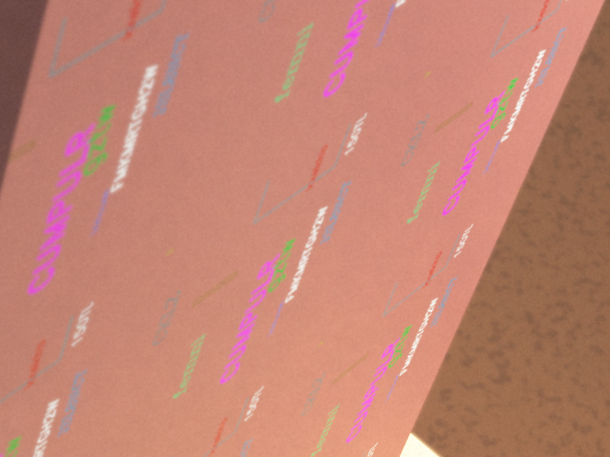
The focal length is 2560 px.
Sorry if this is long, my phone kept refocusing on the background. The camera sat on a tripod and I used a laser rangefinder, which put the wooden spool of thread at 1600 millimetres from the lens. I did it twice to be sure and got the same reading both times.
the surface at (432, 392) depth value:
2577 millimetres.
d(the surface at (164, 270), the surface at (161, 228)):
11 millimetres.
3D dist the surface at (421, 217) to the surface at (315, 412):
41 millimetres.
